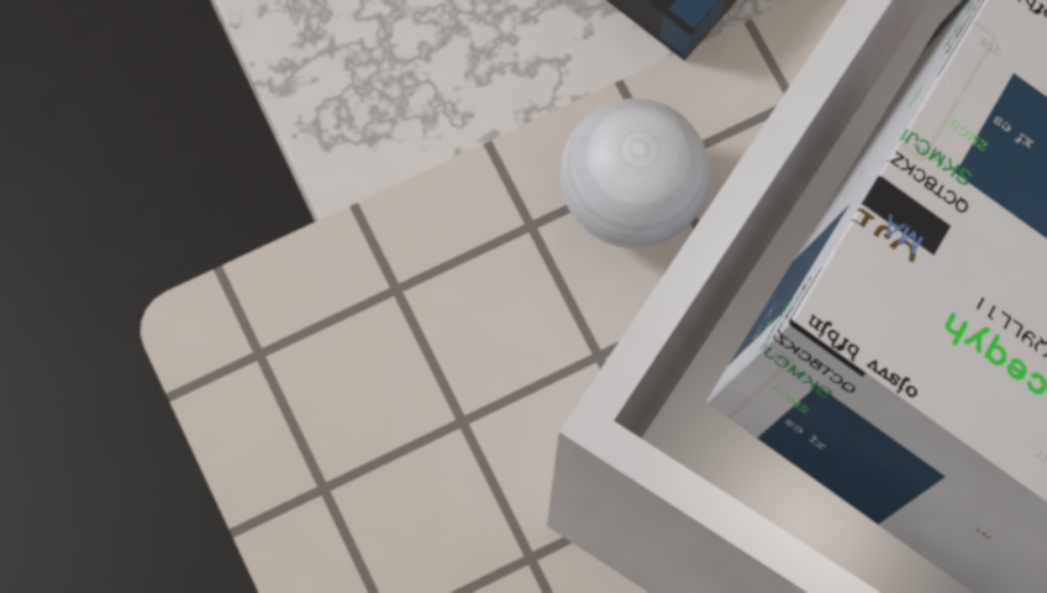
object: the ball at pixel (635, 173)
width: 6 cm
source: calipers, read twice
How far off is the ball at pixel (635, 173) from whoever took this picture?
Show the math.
Real size = 6.0 cm, as given
Opposite edges: (561, 173), (709, 173)
Apparent size = 709 - 561 = 148 px
Focal length ≈ 2230 px
Distance from the camera = focal length * real size / apparent size = 2230 * 6.0 / 148 = 90.4 cm
